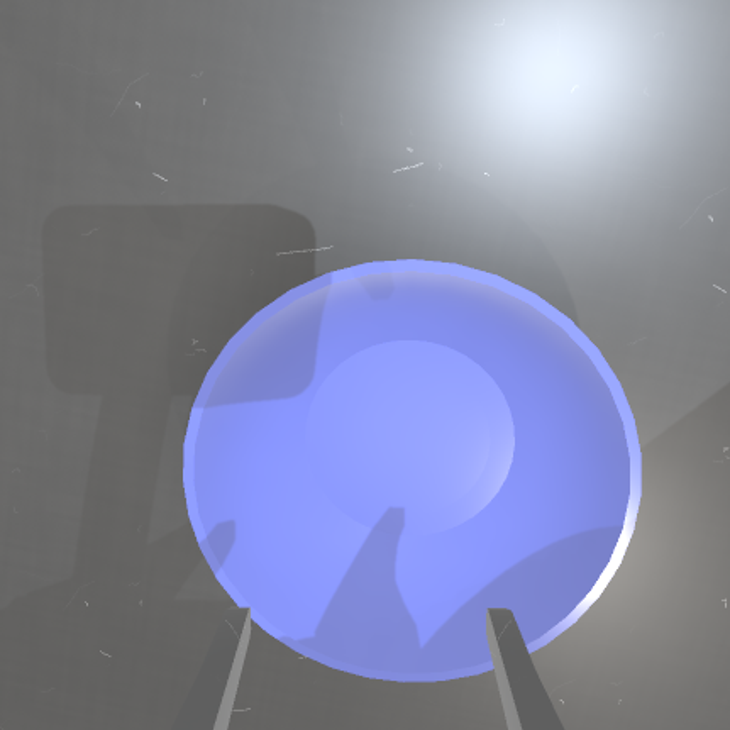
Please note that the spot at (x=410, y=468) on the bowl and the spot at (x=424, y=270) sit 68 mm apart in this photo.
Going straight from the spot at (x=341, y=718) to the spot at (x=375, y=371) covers 119 mm.
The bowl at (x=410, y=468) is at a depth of 201 mm.
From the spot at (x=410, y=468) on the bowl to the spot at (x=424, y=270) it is 68 mm.
